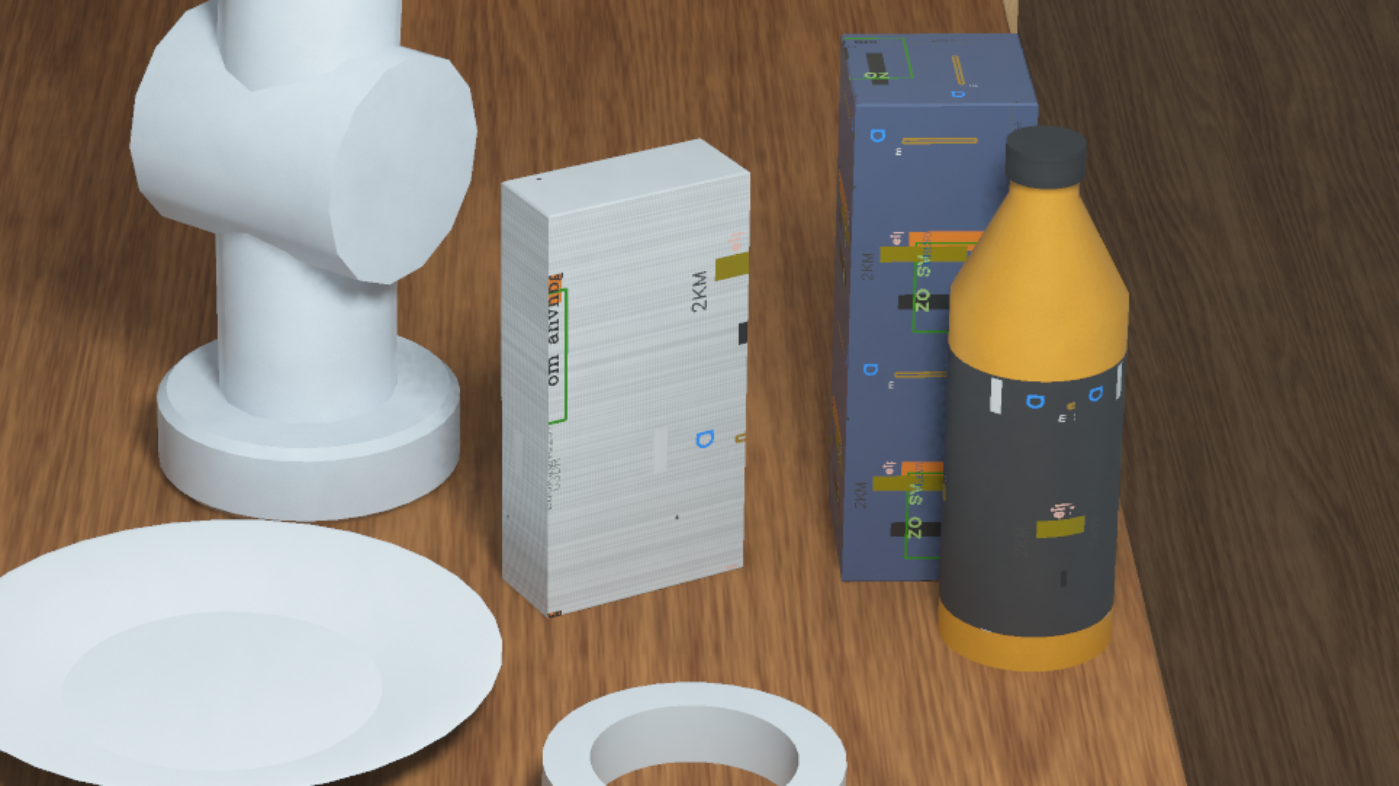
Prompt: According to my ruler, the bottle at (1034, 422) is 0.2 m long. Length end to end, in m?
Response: 0.2

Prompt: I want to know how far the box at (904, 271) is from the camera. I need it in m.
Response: 1.8

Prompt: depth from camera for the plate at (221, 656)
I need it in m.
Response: 1.8

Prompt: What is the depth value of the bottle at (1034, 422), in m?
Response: 1.8

